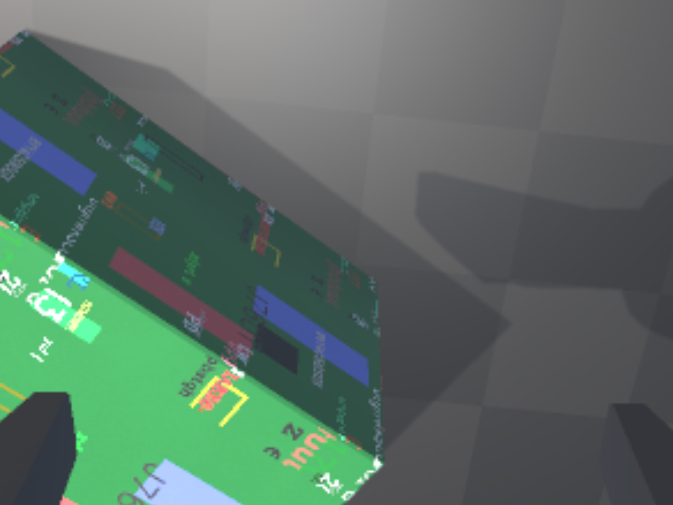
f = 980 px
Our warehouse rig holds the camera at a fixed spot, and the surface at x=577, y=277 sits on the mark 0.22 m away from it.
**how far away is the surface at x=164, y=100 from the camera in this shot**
That's 0.204 m.

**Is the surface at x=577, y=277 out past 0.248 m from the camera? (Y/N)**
N.

